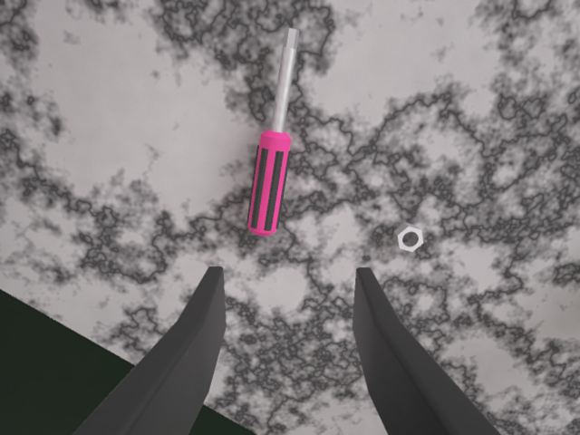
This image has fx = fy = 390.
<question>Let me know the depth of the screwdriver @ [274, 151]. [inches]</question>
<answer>roughly 9 inches</answer>
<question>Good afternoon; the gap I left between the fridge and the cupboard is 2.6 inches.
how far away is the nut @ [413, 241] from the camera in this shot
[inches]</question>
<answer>roughly 10.4 inches</answer>
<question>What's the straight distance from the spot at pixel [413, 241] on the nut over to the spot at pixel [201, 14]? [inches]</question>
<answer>roughly 7.5 inches</answer>
